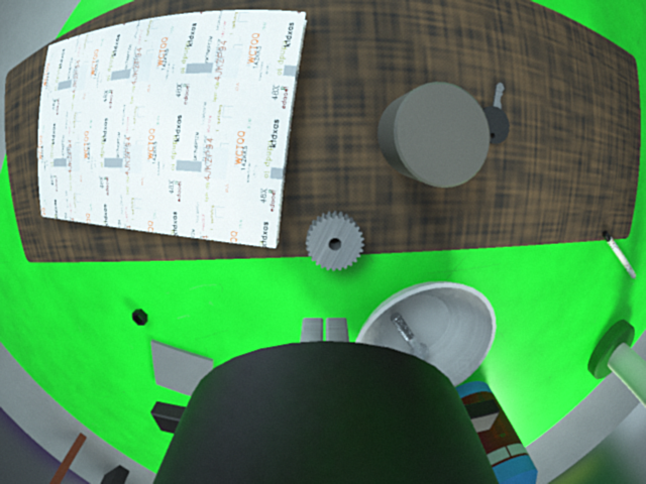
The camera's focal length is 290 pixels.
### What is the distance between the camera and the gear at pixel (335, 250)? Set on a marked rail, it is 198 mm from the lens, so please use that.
198 mm

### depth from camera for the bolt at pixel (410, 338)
223 mm

